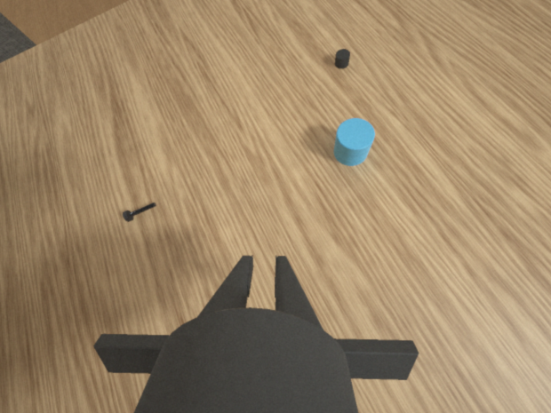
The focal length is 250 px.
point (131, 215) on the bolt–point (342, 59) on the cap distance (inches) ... 11.4
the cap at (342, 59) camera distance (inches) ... 11.2
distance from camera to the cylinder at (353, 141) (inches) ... 9
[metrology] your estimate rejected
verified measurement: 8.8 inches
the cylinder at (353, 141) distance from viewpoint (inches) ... 8.8
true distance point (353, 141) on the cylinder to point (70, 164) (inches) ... 12.7
